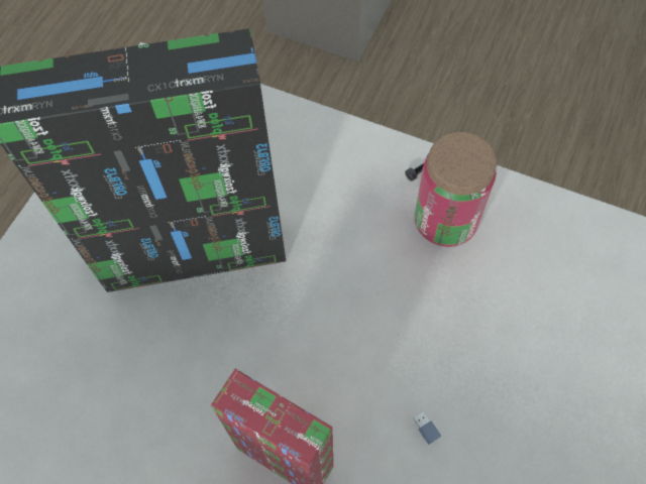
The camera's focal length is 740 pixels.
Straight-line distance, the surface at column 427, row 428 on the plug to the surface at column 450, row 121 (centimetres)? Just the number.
130.5
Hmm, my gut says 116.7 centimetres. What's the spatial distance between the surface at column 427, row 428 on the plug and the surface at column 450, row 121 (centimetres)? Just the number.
130.5
